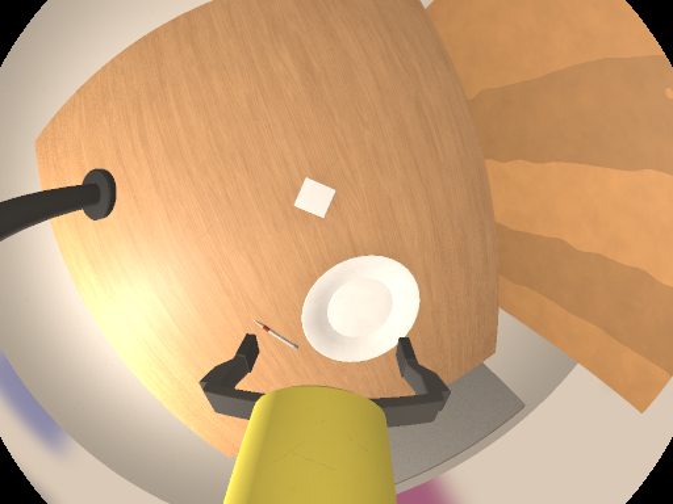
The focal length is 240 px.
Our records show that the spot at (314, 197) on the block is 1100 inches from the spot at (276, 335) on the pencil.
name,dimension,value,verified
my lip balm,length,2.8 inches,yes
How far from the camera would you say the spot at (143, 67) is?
8.8 inches.
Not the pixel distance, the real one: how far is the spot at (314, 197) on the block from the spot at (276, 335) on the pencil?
It looks closer to 9.6 inches, so I'd double-check that 1100 inches.
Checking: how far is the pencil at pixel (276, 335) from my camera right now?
15.5 inches.
